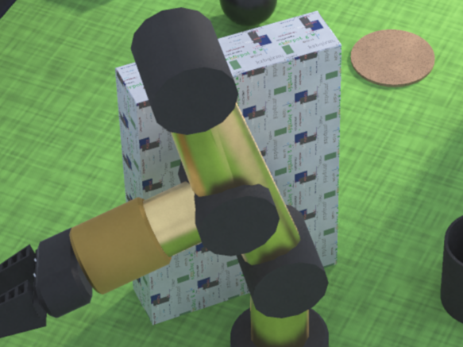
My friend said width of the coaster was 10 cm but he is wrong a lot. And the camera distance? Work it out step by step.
True size ≈ 9.4 cm
Opposite edges: (351, 58), (434, 58)
Size in the image = 434 - 351 = 83 px
Focal length ≈ 2020 px
Distance from the camera = focal length · true size / size in the image = 2020 · 9.4 / 83 = 228.8 cm
